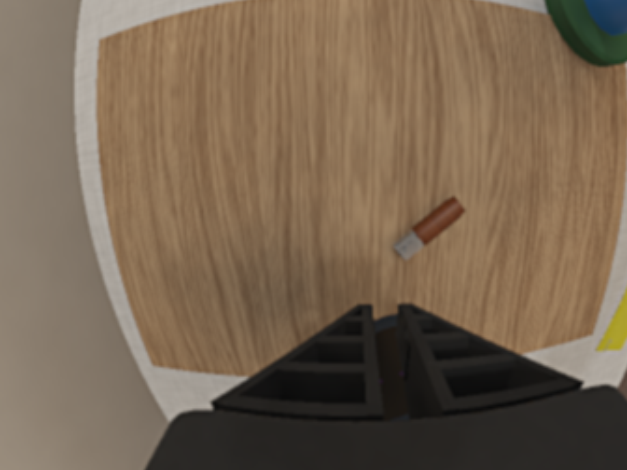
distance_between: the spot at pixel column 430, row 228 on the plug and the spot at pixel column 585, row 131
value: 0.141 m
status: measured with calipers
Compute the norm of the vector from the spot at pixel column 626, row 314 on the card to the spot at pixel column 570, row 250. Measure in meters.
0.136
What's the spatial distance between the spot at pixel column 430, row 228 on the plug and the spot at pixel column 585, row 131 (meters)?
0.141
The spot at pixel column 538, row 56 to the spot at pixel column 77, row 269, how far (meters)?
0.65
